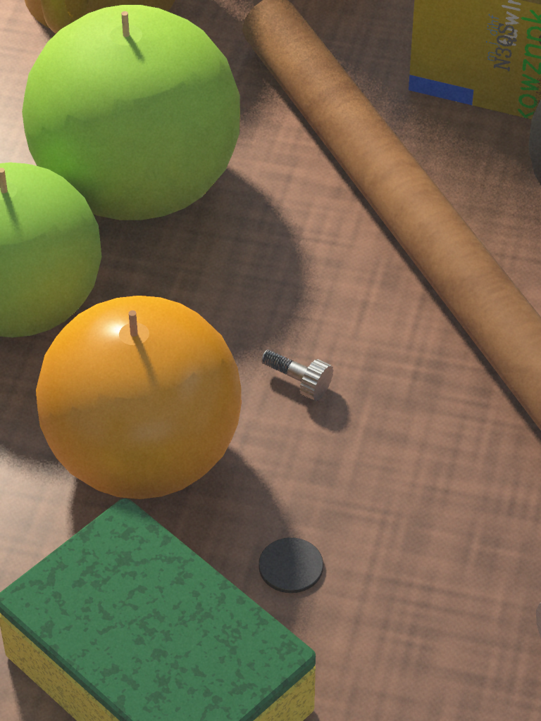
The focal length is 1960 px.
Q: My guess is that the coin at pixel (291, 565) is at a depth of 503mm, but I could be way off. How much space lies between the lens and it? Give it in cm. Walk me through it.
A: Real span ≈ 2.2 cm
Opposite edges: (258, 565), (322, 565)
Apparent span = 322 − 258 = 64 px
Depth = focal length × real span / apparent span = 1960 × 2.2 / 64 = 67.4 cm
